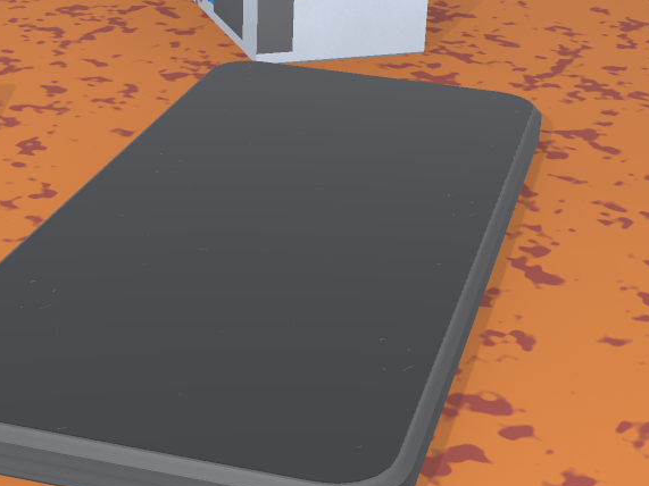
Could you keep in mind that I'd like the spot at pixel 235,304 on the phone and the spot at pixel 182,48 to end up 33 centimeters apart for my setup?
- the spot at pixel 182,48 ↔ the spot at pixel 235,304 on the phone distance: 15 centimeters
